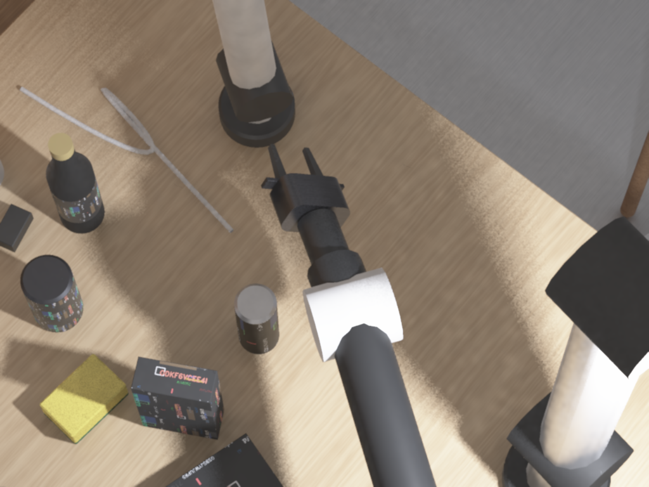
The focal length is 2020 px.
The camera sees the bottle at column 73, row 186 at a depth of 2.53 m.
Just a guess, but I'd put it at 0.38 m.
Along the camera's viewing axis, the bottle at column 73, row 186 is 2.53 m out.
